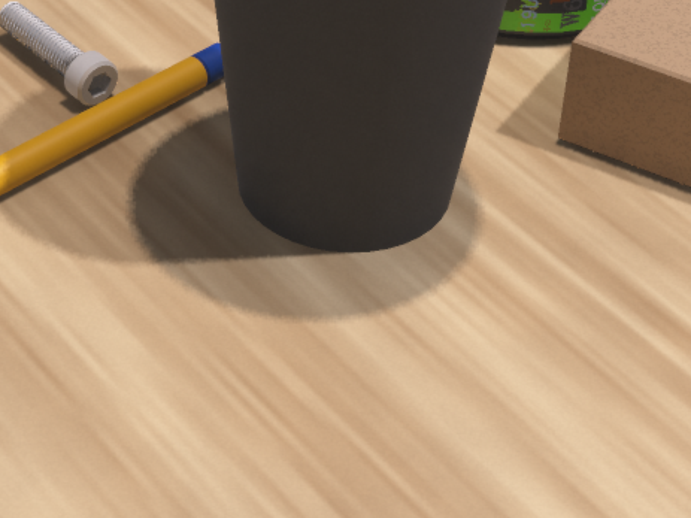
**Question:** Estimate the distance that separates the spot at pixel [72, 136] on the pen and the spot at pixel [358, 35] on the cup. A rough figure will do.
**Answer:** 9 cm

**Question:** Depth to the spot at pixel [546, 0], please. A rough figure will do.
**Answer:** 54 cm

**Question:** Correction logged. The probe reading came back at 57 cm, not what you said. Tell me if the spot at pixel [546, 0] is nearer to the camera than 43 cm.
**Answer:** No

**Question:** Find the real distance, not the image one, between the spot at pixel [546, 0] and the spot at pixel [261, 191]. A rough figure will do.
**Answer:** 11 cm

